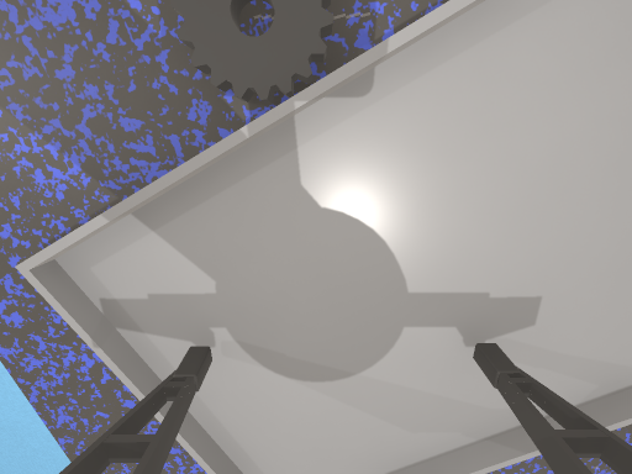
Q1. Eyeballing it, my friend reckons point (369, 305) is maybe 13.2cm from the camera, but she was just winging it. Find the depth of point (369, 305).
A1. Depth: 11.5cm.

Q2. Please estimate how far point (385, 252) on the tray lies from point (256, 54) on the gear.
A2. Roughly 7.7cm in a straight line.

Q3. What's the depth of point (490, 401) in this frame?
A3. About 12.9cm.

